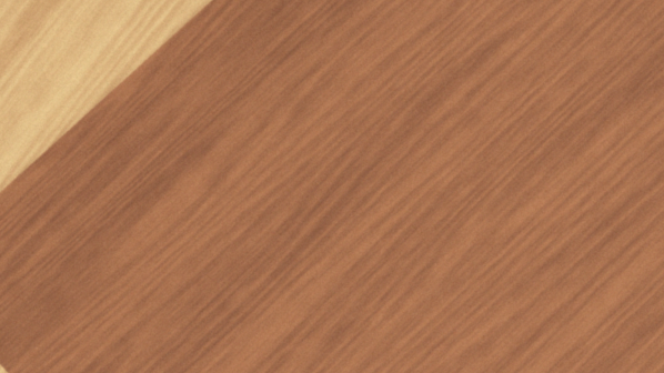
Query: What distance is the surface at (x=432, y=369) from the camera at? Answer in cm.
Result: about 92.8 cm
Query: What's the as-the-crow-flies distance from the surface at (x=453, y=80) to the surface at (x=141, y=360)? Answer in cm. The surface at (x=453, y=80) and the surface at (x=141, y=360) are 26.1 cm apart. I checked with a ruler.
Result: 26.1 cm
